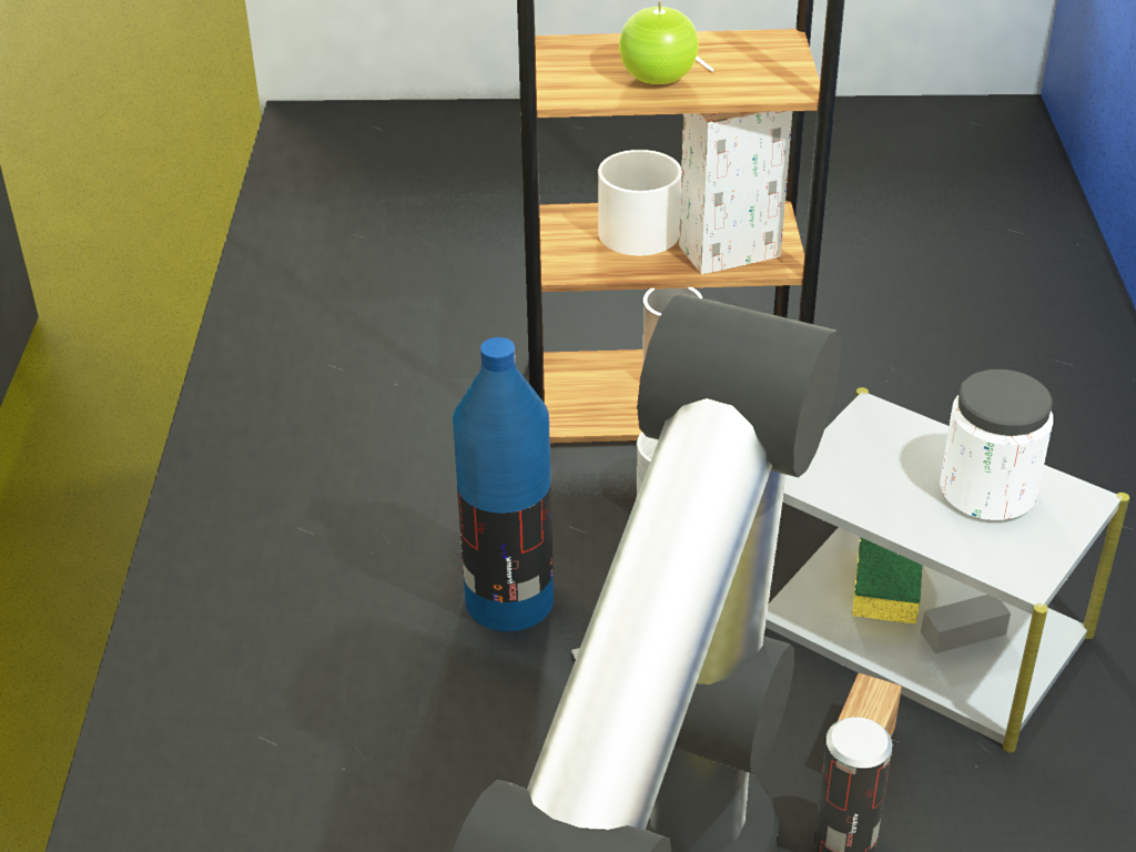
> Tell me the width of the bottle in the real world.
Probably around 0.09 metres.
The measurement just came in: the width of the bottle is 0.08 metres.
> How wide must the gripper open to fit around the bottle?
It's 0.08 metres.
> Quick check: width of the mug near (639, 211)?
0.08 metres
